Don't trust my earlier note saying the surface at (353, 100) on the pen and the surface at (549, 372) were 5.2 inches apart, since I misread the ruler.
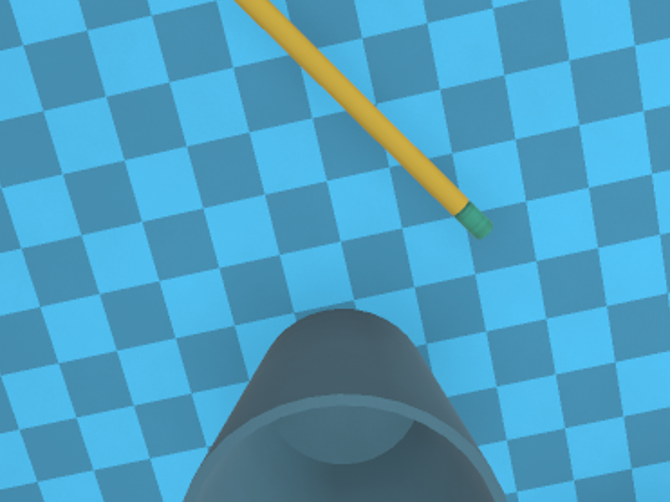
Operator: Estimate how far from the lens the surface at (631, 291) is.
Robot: 14.2 inches
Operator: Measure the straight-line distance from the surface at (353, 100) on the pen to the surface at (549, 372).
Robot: 4.7 inches
